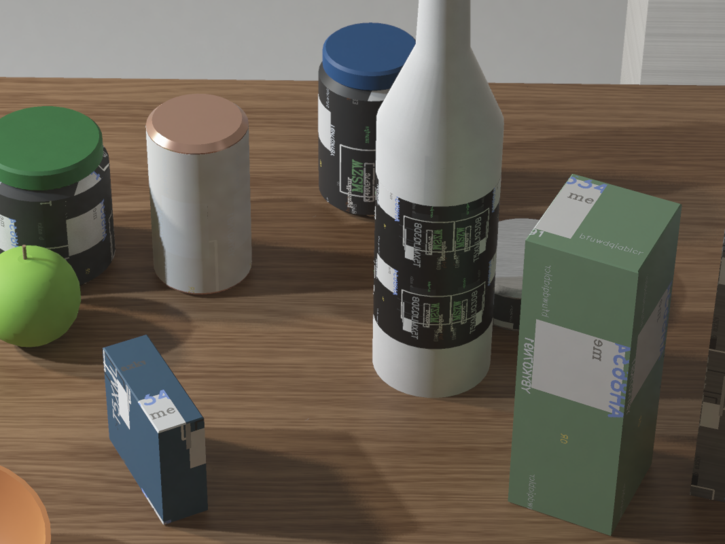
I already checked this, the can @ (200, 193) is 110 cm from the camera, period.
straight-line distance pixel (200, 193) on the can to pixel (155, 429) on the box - 16 cm
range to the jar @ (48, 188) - 110 cm
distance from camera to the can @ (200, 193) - 110 cm
